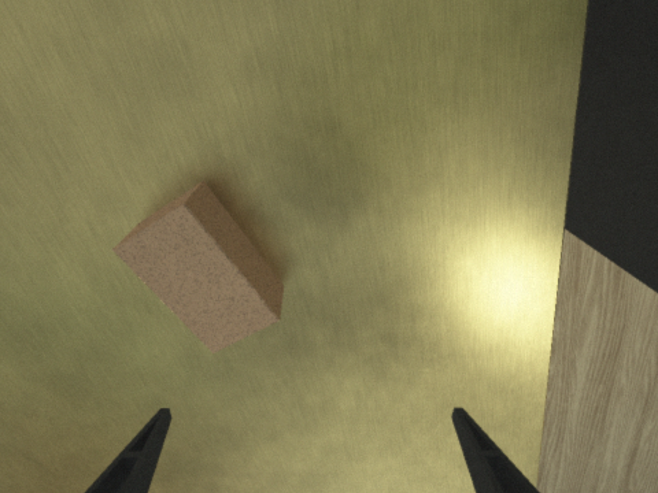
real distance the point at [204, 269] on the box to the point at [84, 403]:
19 cm.
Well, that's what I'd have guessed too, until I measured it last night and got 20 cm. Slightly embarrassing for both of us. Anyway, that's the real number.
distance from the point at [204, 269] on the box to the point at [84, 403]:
20 cm.
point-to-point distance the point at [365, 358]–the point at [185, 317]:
14 cm.
